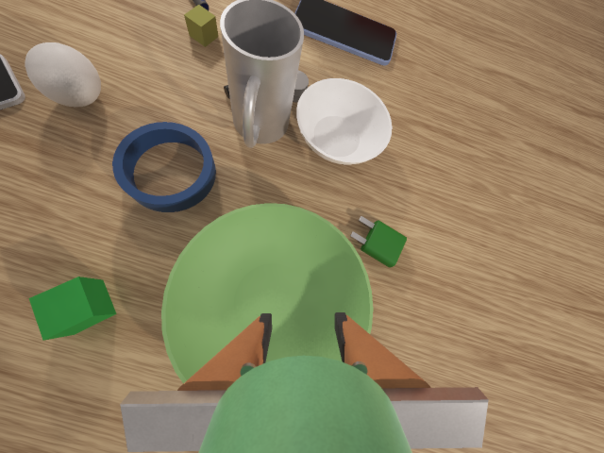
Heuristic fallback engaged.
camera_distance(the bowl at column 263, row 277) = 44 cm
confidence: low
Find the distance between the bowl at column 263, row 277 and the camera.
~26.2 cm.
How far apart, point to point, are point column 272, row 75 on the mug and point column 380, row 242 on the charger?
~19.5 cm.
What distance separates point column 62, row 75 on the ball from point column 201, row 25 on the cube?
~16.1 cm.
